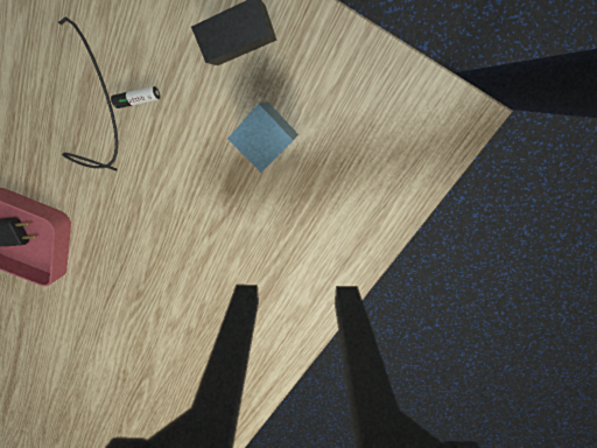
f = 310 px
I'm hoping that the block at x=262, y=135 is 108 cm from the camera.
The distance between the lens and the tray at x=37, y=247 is 43 cm.
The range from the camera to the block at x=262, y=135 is 30 cm.
